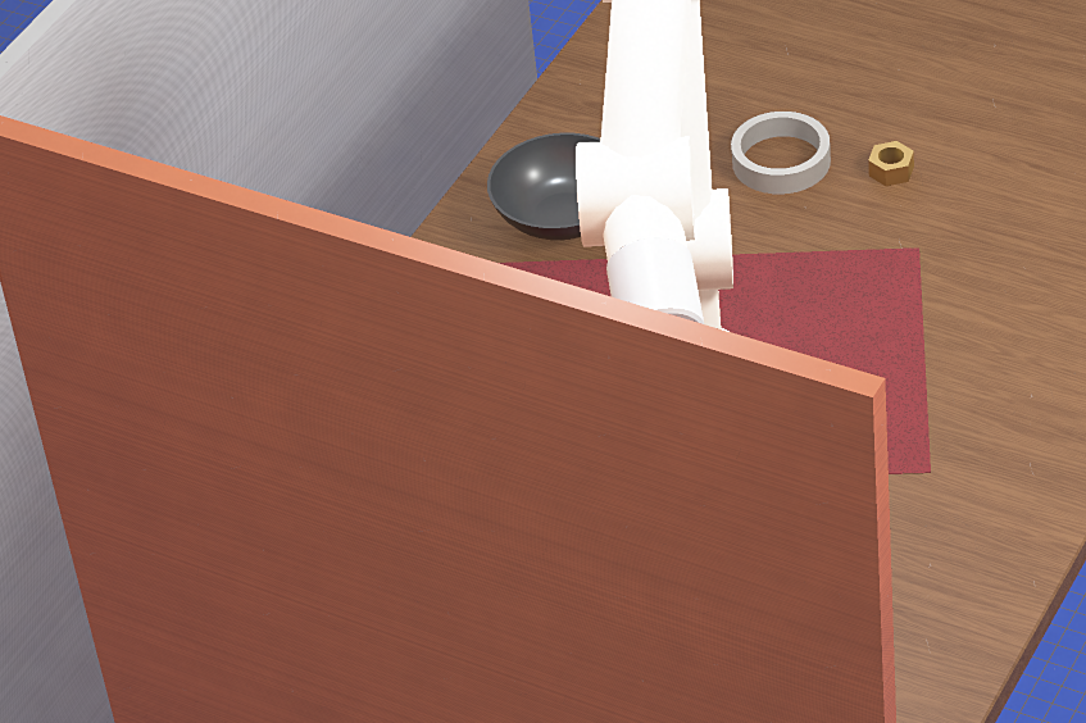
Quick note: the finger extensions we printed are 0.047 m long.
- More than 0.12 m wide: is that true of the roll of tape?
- no
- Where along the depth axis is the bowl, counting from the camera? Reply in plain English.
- Estimated at 3.36 m.
